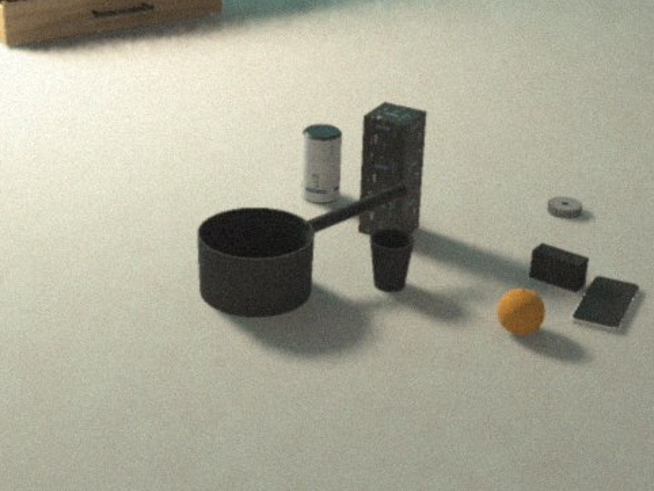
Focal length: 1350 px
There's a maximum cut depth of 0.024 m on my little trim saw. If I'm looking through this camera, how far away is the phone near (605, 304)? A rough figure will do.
2 m
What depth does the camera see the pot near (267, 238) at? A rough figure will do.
2.1 m
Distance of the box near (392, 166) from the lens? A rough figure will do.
2.1 m
